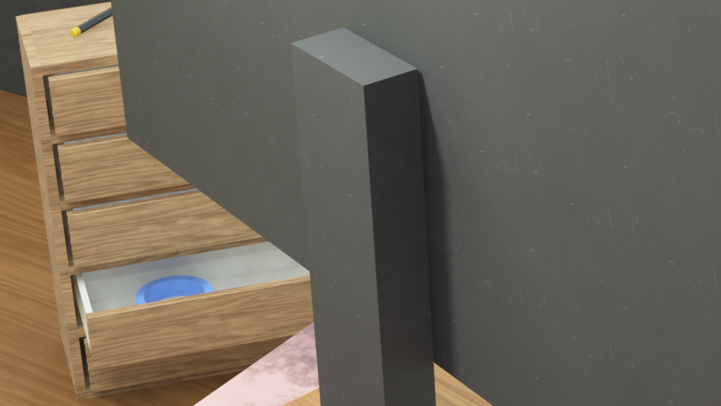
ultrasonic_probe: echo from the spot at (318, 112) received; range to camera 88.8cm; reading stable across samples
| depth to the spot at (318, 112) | 88.8cm. |
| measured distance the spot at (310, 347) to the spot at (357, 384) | 29.8cm. |
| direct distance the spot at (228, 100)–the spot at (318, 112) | 14.1cm. |
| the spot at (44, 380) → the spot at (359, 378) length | 193.7cm. |
